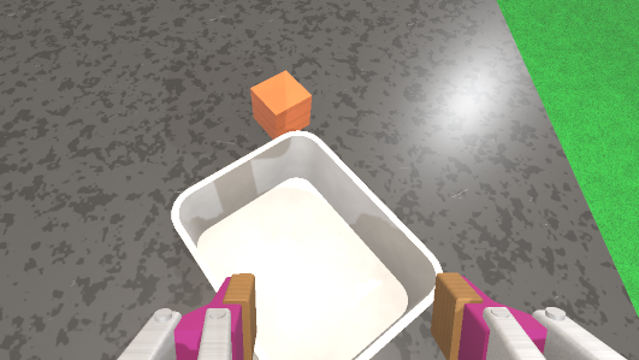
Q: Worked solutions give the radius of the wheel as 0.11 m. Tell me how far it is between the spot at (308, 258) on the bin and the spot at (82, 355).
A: 0.165 m
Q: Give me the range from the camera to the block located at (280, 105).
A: 0.307 m
